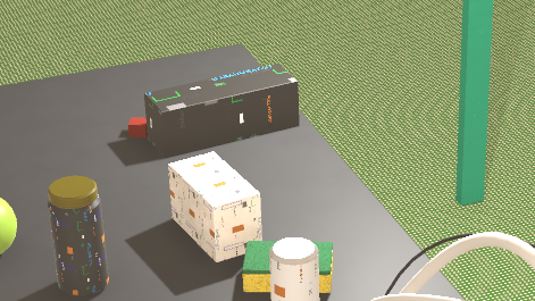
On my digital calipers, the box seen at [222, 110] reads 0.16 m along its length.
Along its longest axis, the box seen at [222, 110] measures 0.16 m.
